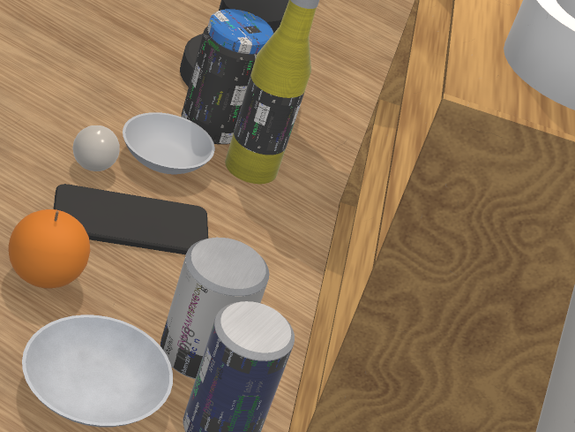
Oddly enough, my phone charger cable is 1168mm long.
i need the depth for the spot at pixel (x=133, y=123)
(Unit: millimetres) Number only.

1347

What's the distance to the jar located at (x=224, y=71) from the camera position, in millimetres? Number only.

1336

